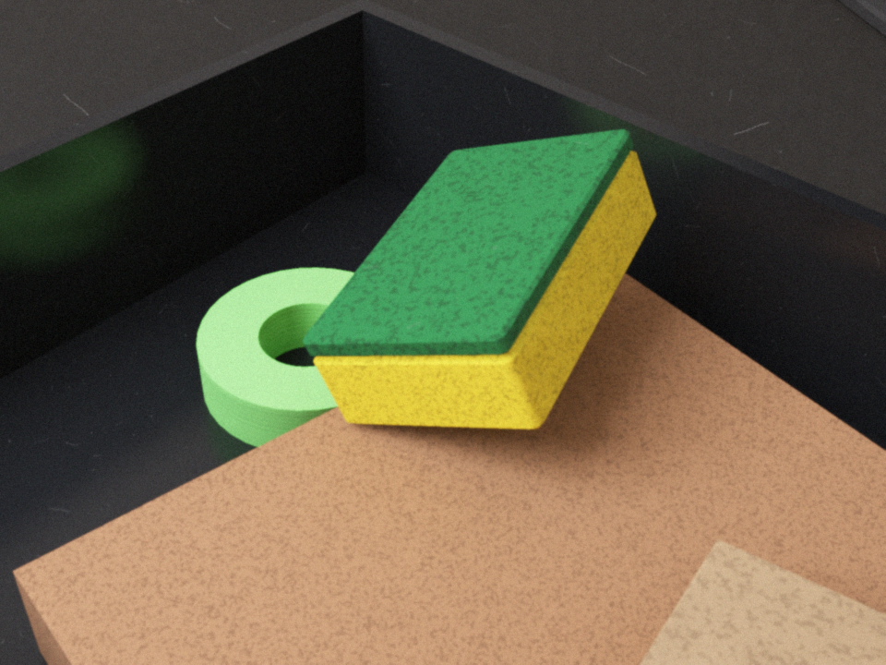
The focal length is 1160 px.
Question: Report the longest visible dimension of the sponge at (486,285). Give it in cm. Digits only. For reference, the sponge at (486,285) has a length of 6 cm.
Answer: 6

